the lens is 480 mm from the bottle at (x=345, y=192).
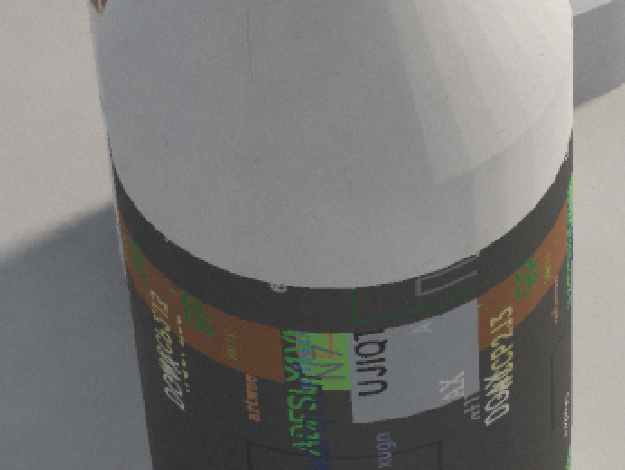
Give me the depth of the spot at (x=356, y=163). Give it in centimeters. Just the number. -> 47.9
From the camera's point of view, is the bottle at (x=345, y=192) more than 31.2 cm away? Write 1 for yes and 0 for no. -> 1
